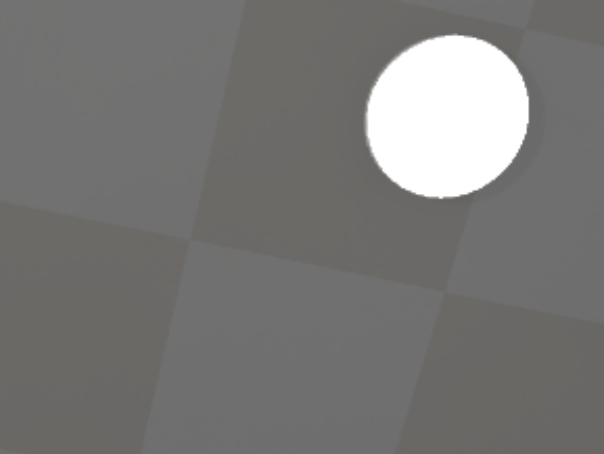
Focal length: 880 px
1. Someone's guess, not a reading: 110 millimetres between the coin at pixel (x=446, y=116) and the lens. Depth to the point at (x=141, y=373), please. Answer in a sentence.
I'd say 138 millimetres.
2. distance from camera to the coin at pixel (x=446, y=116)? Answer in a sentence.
The depth is 135 millimetres.
